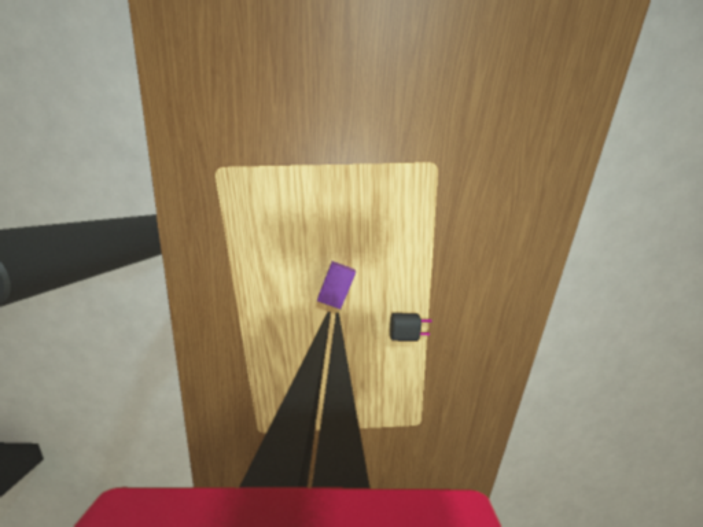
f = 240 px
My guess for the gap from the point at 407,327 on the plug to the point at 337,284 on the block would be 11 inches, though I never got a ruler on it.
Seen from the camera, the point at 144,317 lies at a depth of 45.4 inches.
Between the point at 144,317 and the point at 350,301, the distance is 51.5 inches.
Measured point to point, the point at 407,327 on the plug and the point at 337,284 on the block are 4 inches apart.
